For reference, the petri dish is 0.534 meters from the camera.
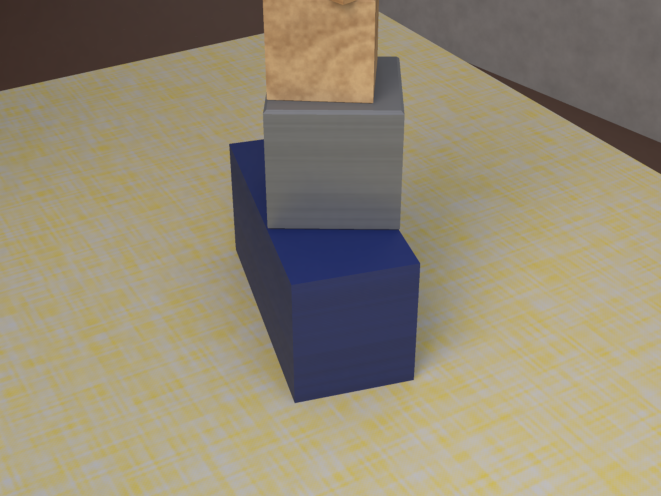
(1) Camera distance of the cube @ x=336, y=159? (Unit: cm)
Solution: 36.2
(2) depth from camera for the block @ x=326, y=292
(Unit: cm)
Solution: 35.7
